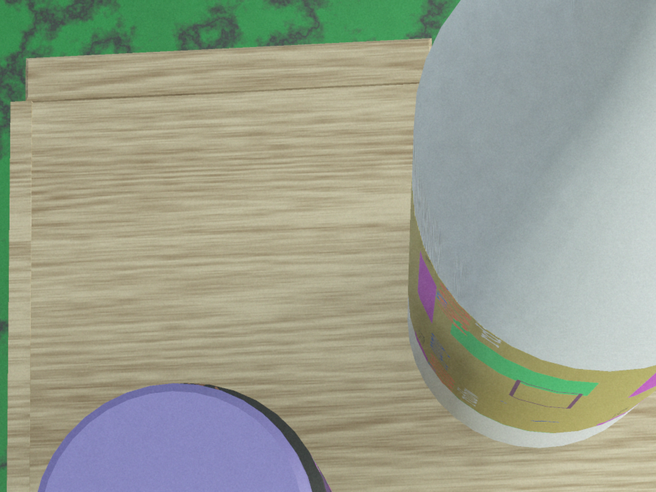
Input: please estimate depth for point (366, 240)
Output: 45.4 cm
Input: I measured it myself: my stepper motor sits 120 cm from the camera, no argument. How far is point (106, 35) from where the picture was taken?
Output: 103.8 cm
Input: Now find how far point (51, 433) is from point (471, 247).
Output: 22.2 cm
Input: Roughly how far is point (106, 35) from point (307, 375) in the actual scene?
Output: 63.6 cm
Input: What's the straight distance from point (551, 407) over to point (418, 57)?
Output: 15.3 cm
